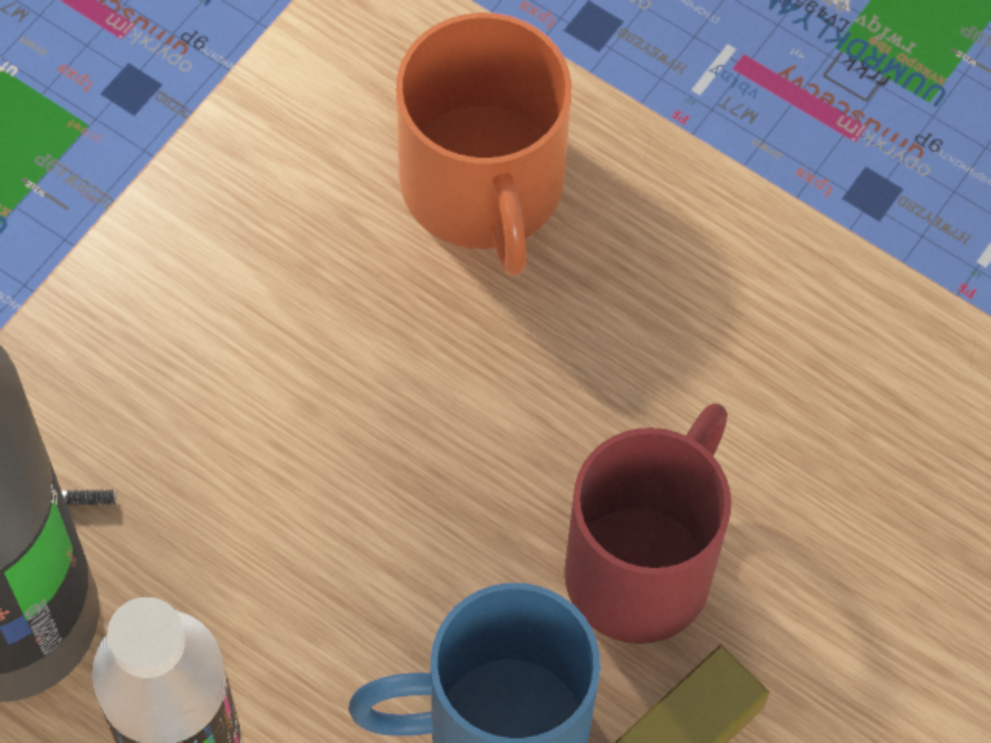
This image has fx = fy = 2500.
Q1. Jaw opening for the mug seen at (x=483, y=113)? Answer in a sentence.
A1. The mug seen at (x=483, y=113) measures 0.081 m across.

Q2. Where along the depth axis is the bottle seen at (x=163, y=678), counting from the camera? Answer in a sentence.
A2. The bottle seen at (x=163, y=678) sits 1.018 m from the camera.

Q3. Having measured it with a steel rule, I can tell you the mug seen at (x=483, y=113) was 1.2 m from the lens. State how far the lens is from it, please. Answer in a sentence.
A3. Relative to the camera, the mug seen at (x=483, y=113) sits at a depth of 1.2 m.

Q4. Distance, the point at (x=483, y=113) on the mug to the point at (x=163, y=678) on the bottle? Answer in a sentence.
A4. Going straight from the point at (x=483, y=113) on the mug to the point at (x=163, y=678) on the bottle covers 0.37 m.

